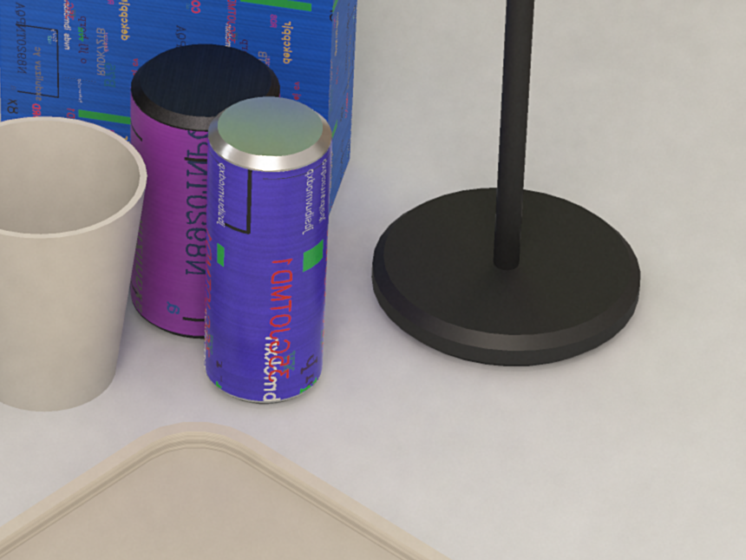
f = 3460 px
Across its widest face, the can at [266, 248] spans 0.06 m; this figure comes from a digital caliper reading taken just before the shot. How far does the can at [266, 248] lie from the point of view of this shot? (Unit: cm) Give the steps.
Real span: about 6.0 cm (from the question)
Endpoints: (205, 249), (326, 251)
Span in pixels = sqrt((326 - 205)^2 + (251 - 249)^2) = 121 px
Distance from the camera = focal length * real span / span in pixels = 3460 * 6.0 / 121 = 171.6 cm
